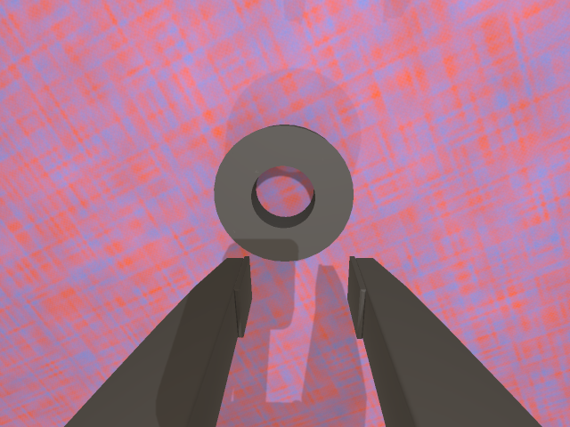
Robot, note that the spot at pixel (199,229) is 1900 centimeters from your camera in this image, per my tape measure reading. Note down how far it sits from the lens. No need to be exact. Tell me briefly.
About 19 centimeters, going by the photo. Is 1900 centimeters a typo?

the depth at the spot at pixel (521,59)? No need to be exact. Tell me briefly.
Approximately 15 centimeters.

